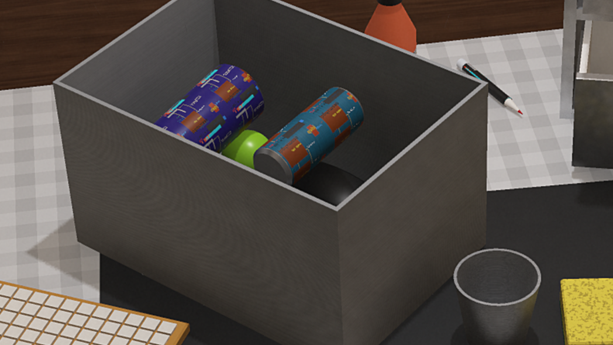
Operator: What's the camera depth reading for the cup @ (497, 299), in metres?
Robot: 2.09
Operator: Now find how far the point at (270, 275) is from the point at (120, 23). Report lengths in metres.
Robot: 0.69
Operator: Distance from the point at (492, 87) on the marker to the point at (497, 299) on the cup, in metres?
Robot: 0.41
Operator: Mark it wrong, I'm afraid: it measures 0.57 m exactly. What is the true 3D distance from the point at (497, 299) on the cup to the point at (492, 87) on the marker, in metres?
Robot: 0.57
